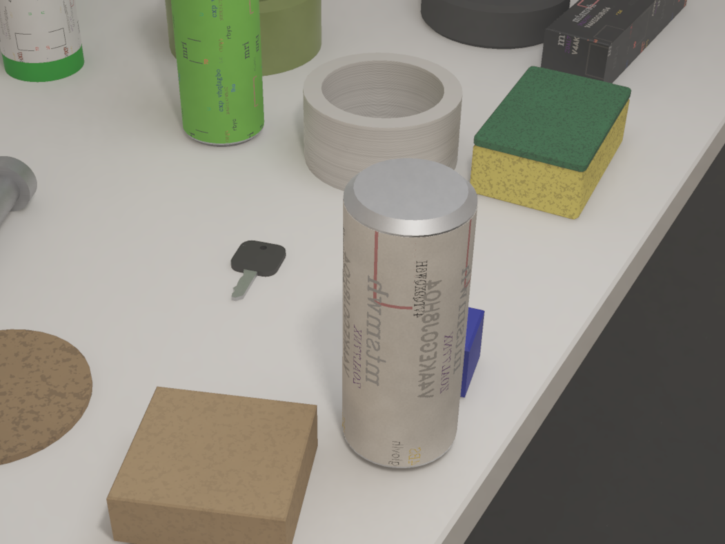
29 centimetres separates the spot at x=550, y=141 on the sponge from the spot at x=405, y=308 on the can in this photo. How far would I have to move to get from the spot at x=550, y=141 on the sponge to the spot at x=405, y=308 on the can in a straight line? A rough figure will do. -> 29 centimetres
